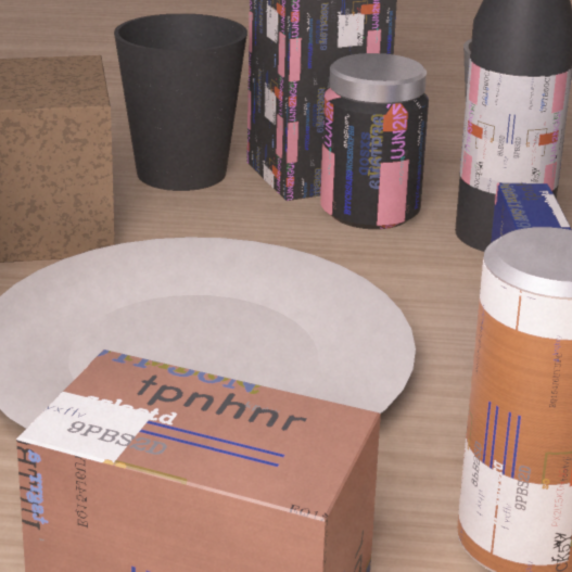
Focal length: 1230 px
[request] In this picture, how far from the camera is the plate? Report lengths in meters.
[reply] 0.665
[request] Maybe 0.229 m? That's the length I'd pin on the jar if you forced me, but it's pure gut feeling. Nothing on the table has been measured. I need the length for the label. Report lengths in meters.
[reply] 0.111
